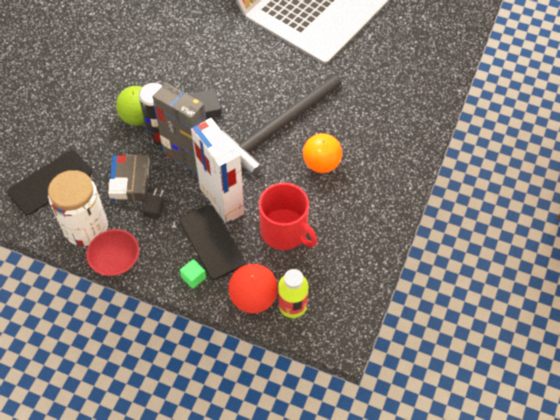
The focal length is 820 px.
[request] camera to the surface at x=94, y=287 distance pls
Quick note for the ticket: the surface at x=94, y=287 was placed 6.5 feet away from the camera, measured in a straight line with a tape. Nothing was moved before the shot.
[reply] 6.5 feet
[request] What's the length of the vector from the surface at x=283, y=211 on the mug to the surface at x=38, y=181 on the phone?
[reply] Approximately 1.4 feet
